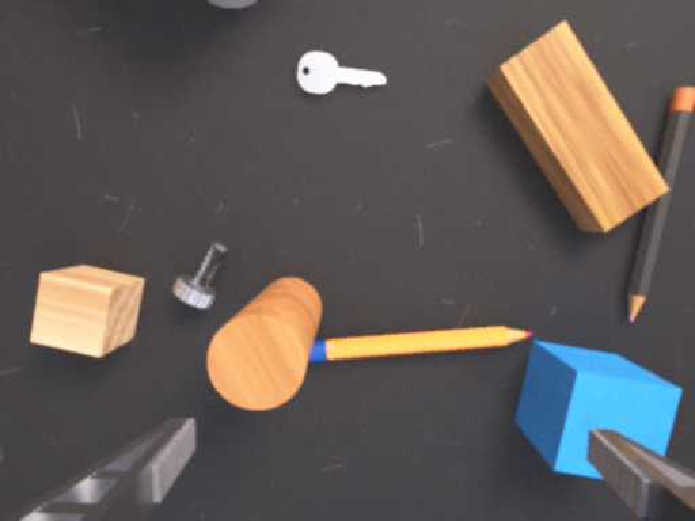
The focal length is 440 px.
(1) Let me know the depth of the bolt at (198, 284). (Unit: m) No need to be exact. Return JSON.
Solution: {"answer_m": 0.2}
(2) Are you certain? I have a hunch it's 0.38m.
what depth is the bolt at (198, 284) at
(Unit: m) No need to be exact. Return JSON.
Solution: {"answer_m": 0.2}
